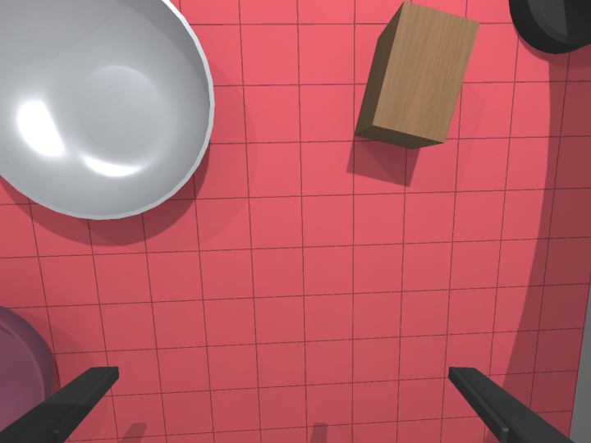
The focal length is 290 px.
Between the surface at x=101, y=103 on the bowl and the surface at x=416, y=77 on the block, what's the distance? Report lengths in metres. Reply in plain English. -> Somewhere around 0.232 m.
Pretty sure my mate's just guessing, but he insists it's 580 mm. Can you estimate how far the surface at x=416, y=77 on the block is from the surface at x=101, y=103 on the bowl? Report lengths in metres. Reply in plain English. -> Roughly 0.232 m.
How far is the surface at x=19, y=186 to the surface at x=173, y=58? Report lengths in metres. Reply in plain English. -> Around 0.138 m.
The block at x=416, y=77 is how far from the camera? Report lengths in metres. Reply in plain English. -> It's roughly 0.19 m from the lens.
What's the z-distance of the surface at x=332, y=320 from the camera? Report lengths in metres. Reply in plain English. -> It's about 0.268 m away.
